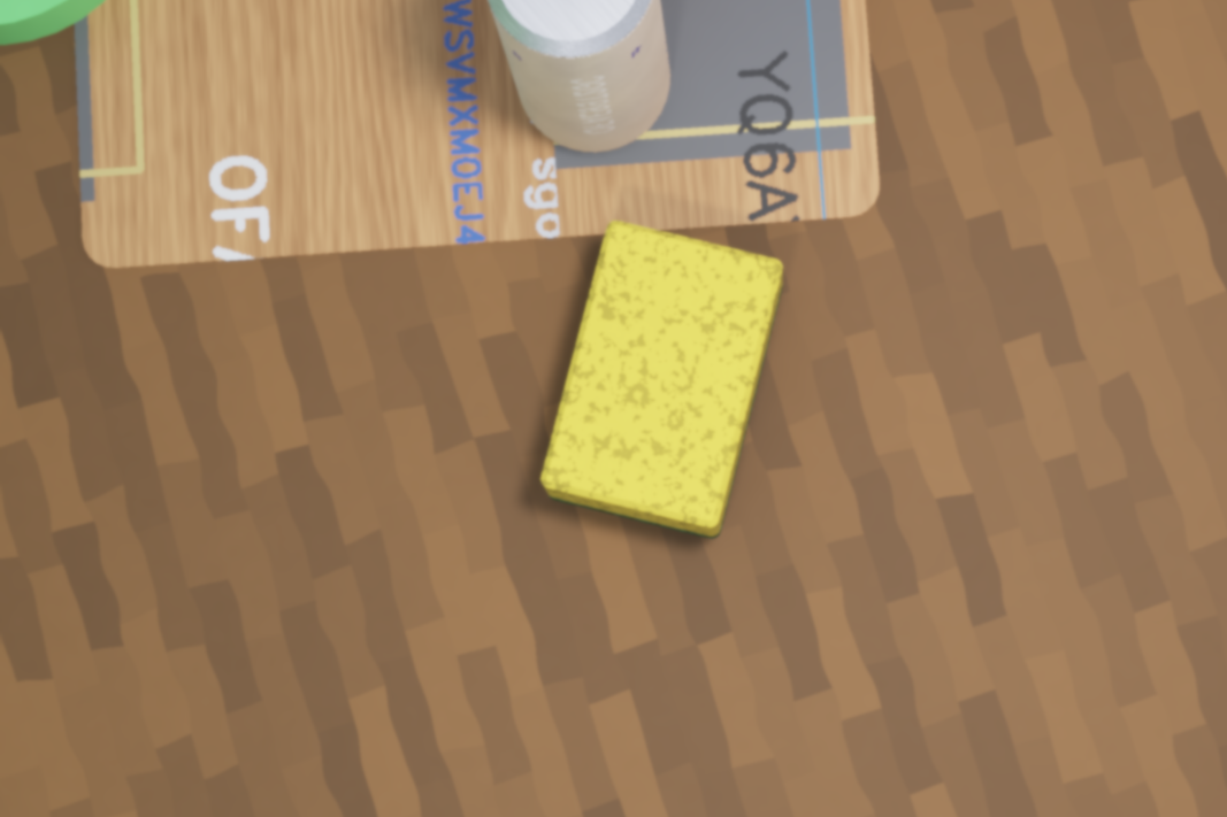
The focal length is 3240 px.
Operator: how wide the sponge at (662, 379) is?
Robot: 6.2 centimetres
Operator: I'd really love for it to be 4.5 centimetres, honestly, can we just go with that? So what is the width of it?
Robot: 6.2 centimetres
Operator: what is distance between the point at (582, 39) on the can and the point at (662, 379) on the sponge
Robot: 13.5 centimetres
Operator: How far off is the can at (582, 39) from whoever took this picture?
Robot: 99.4 centimetres
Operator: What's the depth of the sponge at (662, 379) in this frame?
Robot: 107.7 centimetres
